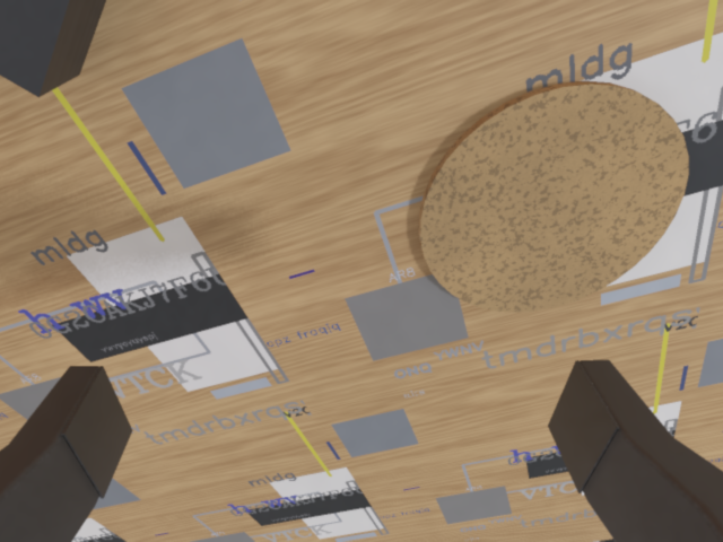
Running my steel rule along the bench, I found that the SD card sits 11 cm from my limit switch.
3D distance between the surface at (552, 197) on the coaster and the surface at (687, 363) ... 13 cm
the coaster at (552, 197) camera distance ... 15.5 cm
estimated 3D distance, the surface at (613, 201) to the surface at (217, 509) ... 29.1 cm
